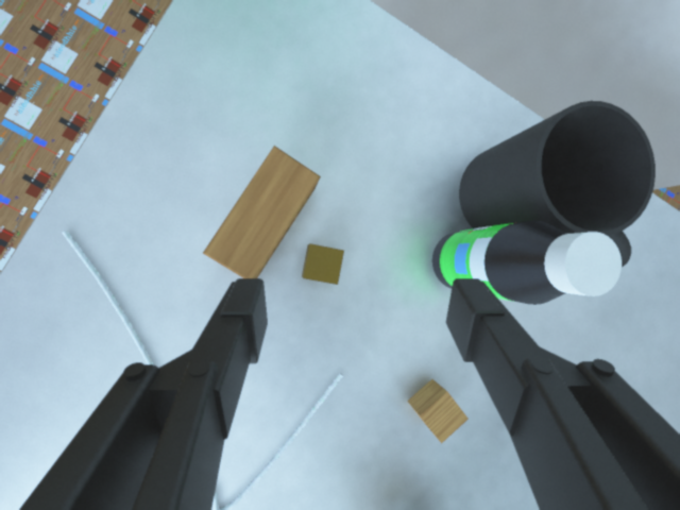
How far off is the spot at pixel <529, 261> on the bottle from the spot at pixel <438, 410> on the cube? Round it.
14 cm.
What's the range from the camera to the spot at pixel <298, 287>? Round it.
27 cm.
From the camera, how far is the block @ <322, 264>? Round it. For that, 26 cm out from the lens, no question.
26 cm.
